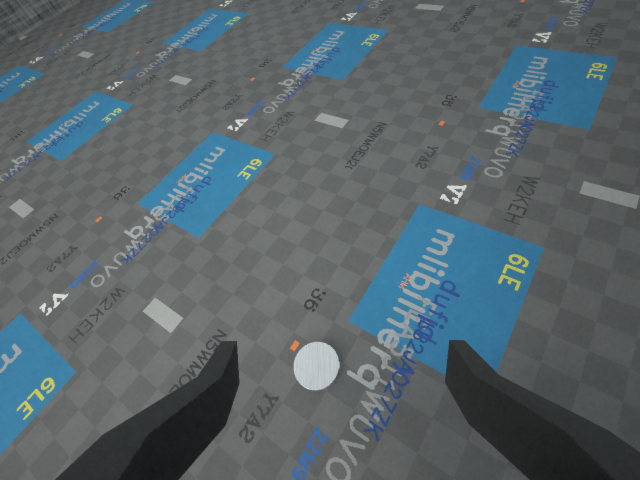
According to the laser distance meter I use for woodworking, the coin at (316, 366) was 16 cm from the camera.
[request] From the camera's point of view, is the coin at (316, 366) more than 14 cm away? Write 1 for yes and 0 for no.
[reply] 1
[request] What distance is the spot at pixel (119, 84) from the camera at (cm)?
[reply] The z-distance from the camera to the spot at pixel (119, 84) is 36 cm.
